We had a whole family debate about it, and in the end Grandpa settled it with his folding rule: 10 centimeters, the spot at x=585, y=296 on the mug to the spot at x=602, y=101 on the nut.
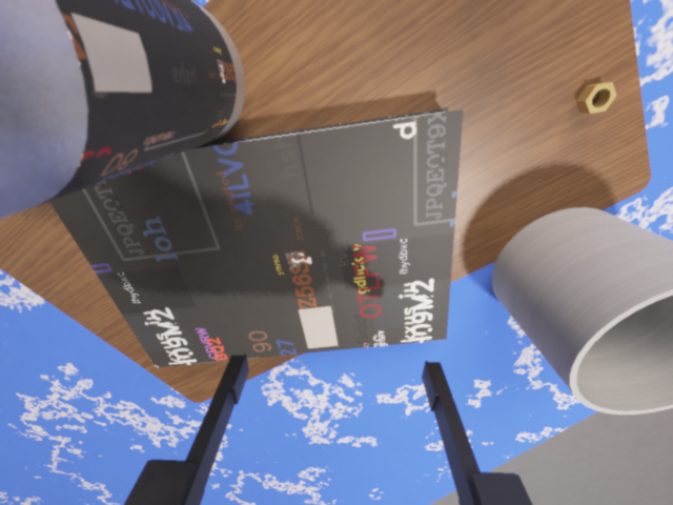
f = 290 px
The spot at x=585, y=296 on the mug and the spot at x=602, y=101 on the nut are 10 centimeters apart.
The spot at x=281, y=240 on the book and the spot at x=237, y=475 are 32.9 centimeters apart.
